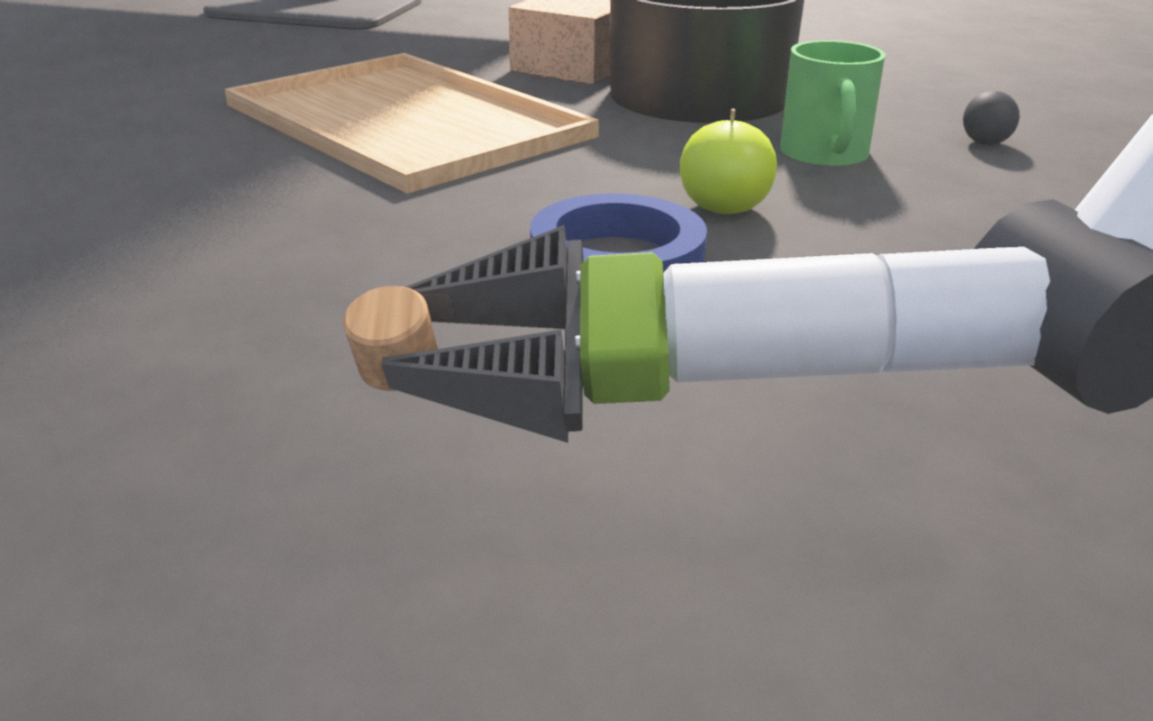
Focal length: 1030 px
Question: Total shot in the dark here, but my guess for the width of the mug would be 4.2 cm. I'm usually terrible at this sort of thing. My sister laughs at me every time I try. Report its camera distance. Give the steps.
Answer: Physical size ≈ 6.8 cm
Edge pixels: (785, 97), (876, 108)
Apparent size = √((876 - 785)² + (108 - 97)²) = 92 px
Depth = focal length × physical size / apparent size = 1030 × 6.8 / 92 = 76.1 cm
